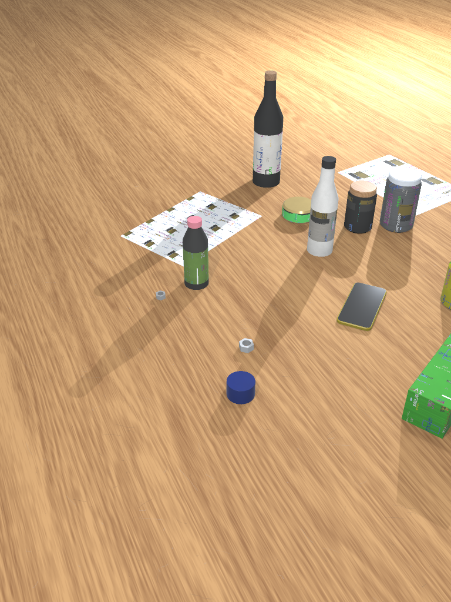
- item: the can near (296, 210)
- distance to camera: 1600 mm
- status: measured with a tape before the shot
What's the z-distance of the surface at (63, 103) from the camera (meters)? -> 2.27 metres
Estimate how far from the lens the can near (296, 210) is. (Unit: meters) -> 1.6 metres
